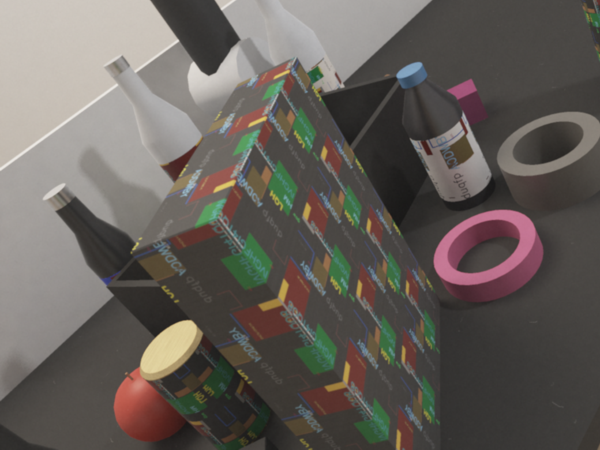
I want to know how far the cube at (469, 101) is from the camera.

Approximately 83.8 cm.

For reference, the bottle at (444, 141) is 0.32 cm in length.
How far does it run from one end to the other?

About 17.8 cm, going by the photo. Is 0.32 cm a typo?

